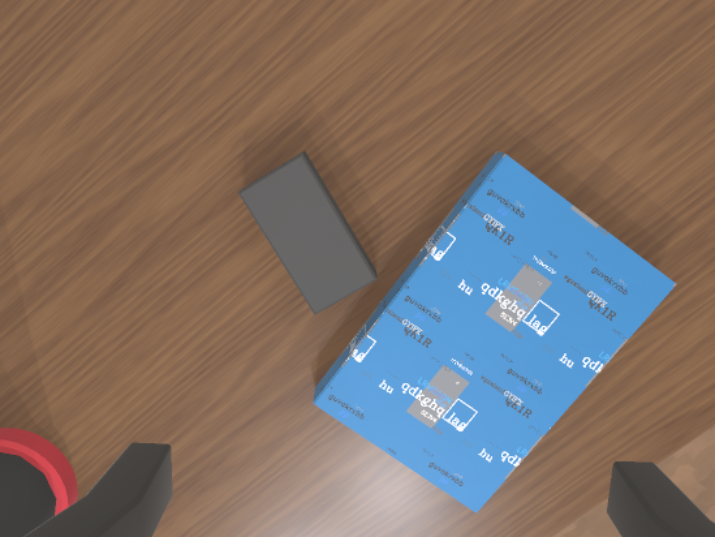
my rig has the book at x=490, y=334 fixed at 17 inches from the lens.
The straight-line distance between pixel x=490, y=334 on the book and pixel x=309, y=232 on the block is 5 inches.
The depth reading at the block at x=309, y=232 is 16 inches.
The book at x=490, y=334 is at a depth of 17 inches.
